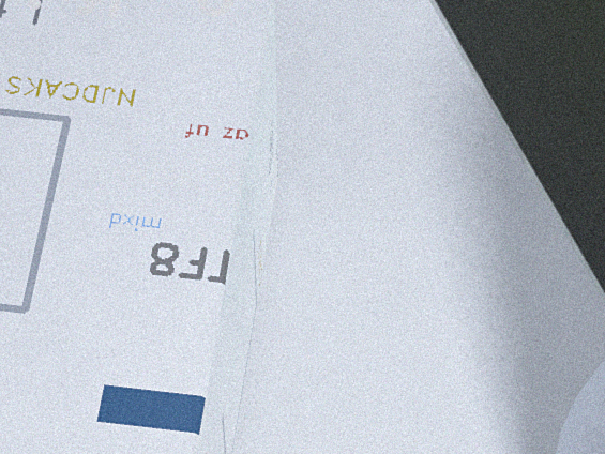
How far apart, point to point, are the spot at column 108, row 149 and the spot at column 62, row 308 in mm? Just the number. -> 38
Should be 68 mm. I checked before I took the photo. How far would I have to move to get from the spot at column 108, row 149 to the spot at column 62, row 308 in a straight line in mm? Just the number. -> 68
